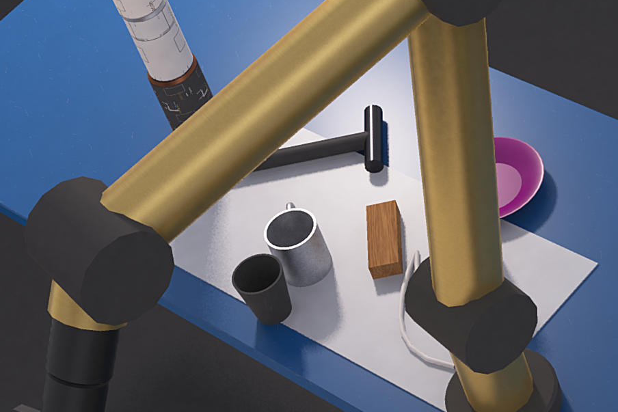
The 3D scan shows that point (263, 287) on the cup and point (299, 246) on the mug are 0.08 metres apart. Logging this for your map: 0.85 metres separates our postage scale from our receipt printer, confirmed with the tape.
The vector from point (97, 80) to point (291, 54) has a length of 1.12 metres.
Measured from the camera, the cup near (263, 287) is 2.65 metres away.
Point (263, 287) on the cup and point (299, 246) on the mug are 0.08 metres apart.
